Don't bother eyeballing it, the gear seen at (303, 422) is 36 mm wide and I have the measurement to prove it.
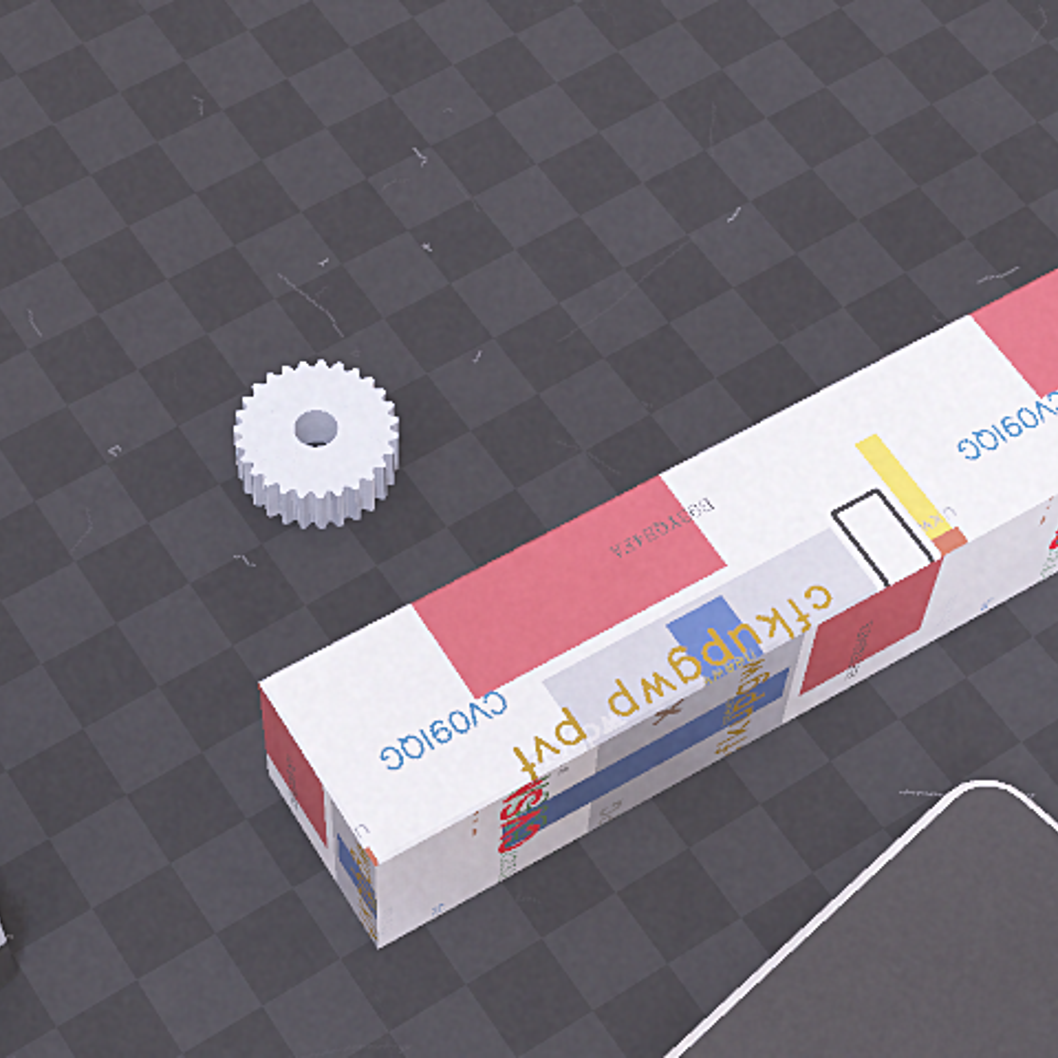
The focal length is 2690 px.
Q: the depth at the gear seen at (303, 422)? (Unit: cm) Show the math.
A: True size ≈ 3.6 cm, as given
Endpoints: (236, 445), (397, 445)
Size in the image = 397 - 236 = 161 px
Distance from the camera = focal length · true size / size in the image = 2690 · 3.6 / 161 = 60.1 cm
